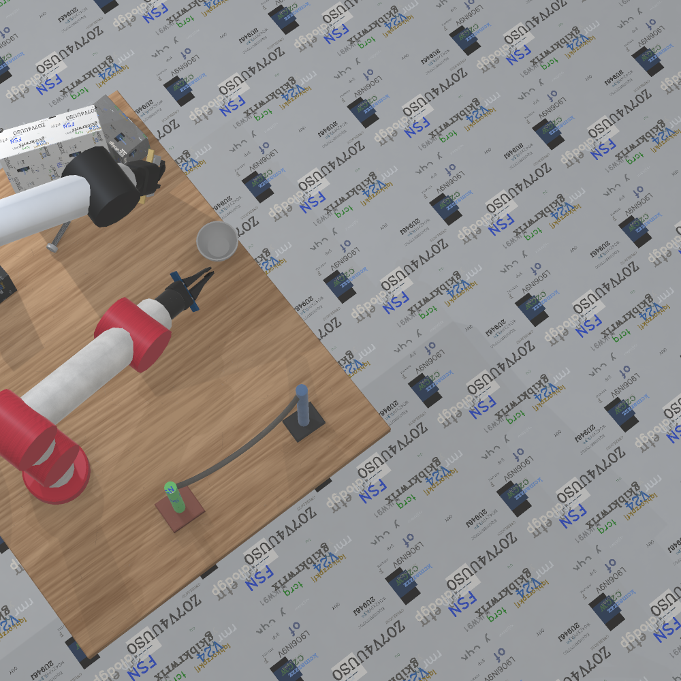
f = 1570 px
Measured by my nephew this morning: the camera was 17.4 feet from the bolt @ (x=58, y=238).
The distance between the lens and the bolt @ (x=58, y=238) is 17.4 feet.
